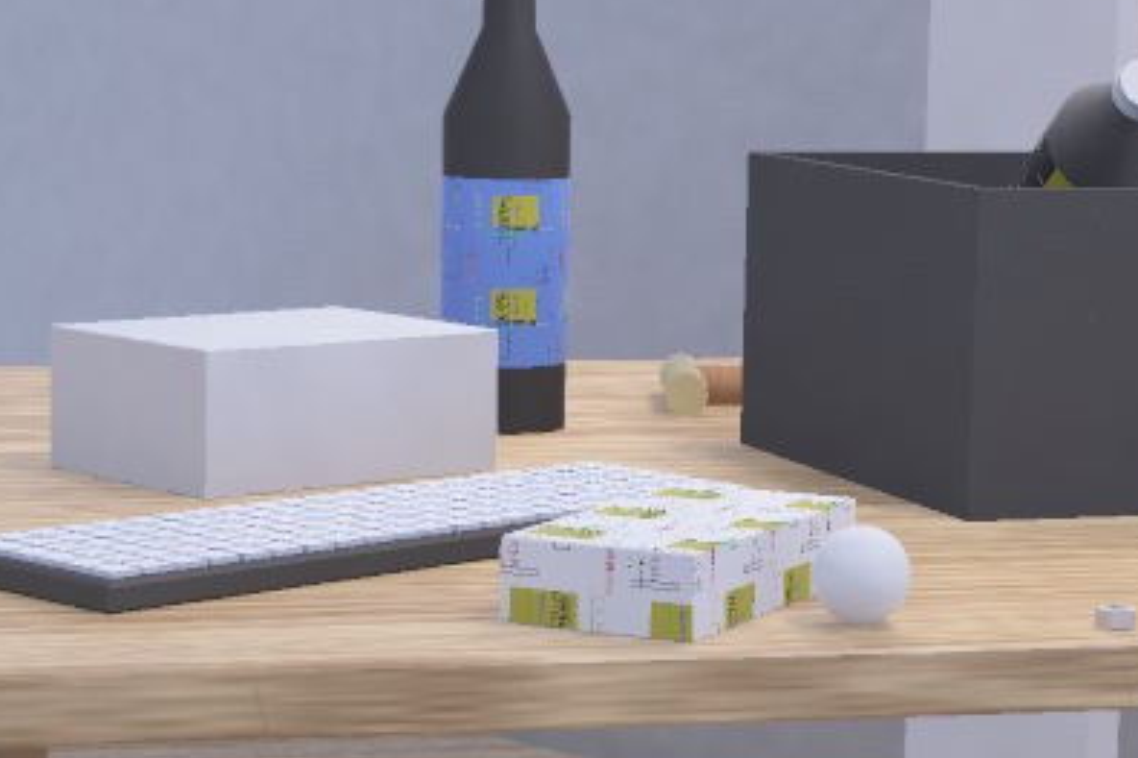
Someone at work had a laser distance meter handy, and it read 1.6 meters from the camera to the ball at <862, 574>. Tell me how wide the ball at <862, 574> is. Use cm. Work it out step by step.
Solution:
Distance: about 160.0 cm (from the question)
Opposite edges: (827, 541), (894, 608)
Span in pixels = sqrt((894 - 827)^2 + (608 - 541)^2) = 95 px
Focal length: about 3810 px
Real span = distance * span in pixels / focal length = 160.0 * 95 / 3810 = 4.0 cm
